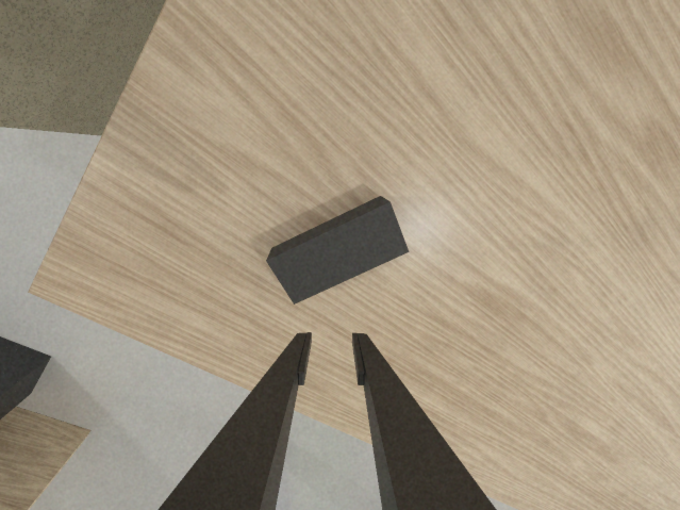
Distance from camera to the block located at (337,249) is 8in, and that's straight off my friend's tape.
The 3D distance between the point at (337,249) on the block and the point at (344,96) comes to 5in.
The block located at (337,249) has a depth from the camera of 8in.
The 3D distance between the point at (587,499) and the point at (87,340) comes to 57in.
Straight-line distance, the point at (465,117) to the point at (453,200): 3in.
